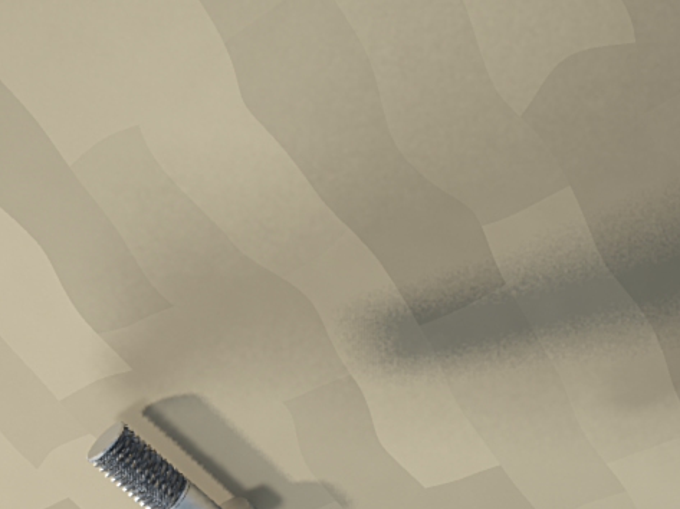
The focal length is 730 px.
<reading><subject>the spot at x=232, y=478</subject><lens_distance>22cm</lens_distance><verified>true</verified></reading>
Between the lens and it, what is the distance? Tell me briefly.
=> That's given as 22cm.
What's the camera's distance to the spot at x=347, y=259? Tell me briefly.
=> 18.2cm.
